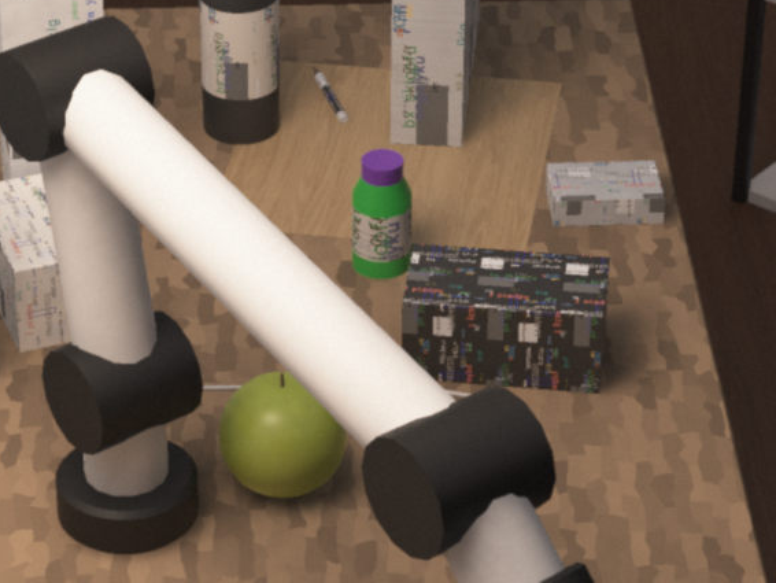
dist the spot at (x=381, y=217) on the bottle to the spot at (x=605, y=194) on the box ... 0.18 m.
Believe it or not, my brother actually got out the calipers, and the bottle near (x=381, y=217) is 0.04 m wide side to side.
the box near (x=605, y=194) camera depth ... 2.24 m.
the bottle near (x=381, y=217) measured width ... 0.04 m.
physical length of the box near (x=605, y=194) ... 0.08 m.
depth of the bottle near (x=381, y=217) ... 2.17 m.
